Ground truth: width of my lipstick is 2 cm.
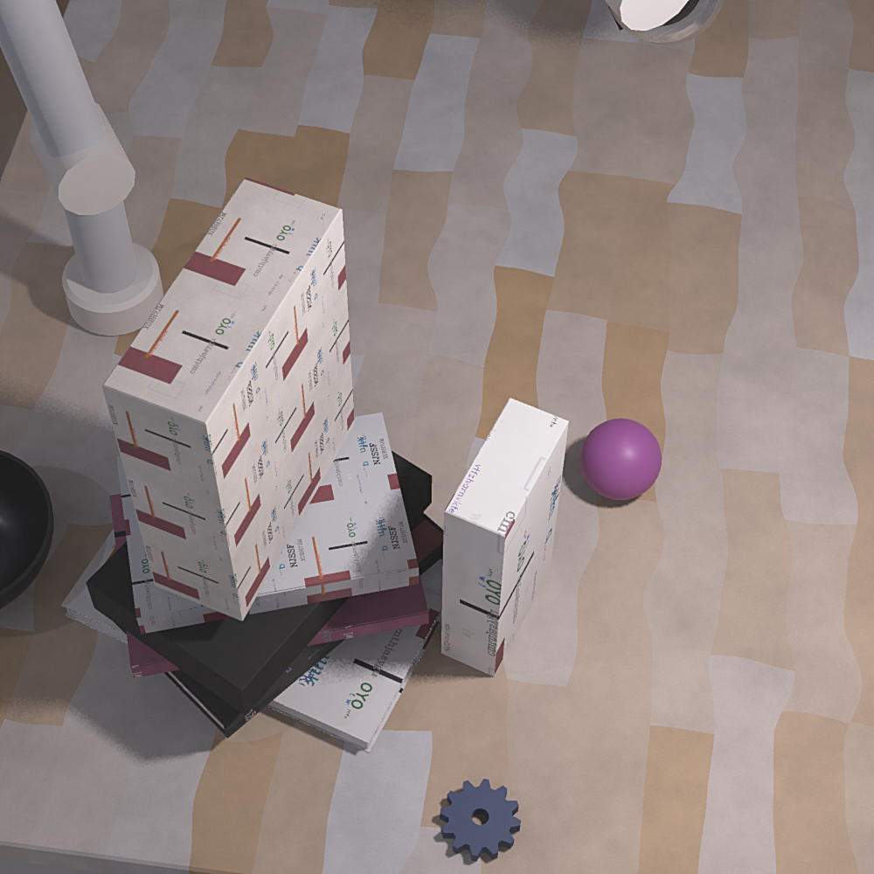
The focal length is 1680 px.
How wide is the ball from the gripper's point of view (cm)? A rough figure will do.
roughly 6 cm
